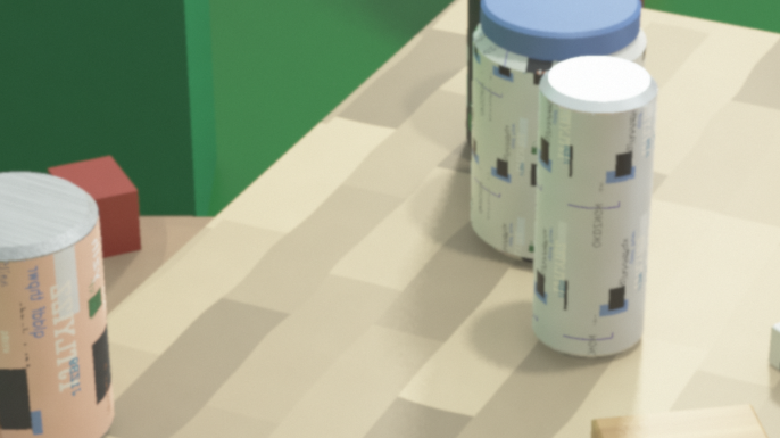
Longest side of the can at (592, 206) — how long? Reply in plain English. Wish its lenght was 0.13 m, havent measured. Along its longest axis, the can at (592, 206) measures 0.14 m.
